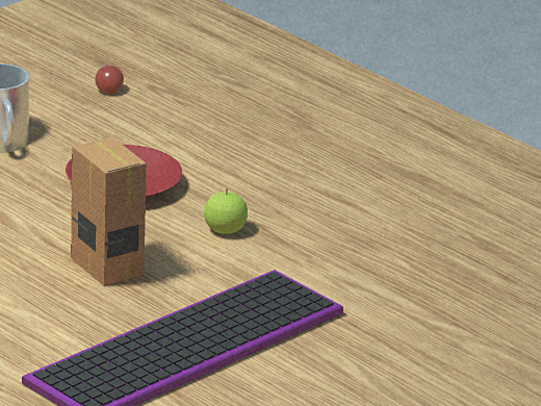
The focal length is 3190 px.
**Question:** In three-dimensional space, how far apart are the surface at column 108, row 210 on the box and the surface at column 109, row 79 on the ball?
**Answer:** 2 feet

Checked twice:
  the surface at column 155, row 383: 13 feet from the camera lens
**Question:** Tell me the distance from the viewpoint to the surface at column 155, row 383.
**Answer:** 13 feet

